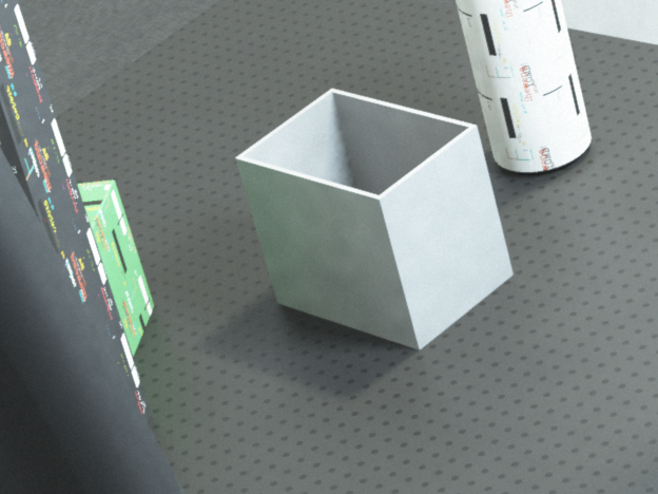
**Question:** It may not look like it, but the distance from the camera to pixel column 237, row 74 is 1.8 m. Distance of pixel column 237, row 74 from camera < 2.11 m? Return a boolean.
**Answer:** True

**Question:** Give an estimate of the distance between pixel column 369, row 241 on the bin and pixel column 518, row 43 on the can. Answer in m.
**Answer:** 0.16 m

